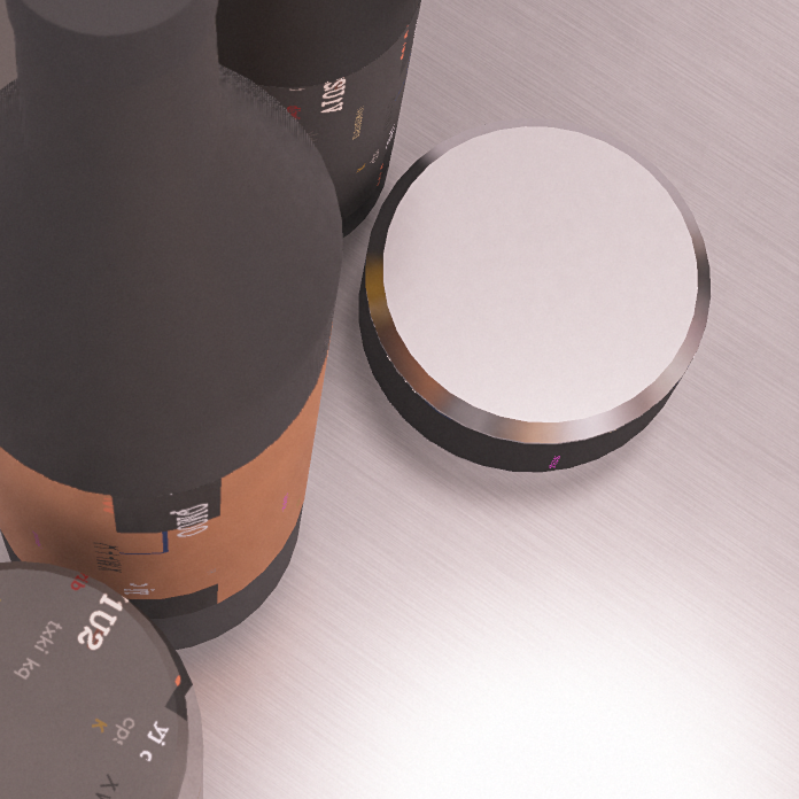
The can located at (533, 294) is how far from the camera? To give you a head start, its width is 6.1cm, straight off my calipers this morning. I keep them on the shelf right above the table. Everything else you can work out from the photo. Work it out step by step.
True size ≈ 6.1 cm, as given
Edges: (366, 262), (703, 330)
Size in pixels = √((703 − 366)² + (330 − 262)²) = 344 px
Focal length ≈ 2430 px
Depth = focal length × true size ÷ size in pixels = 2430 × 6.1 ÷ 344 = 43.1 cm
